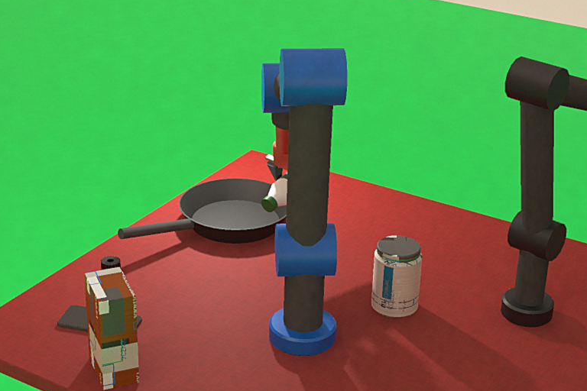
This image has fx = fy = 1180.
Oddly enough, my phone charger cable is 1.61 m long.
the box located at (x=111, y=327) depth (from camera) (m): 1.91
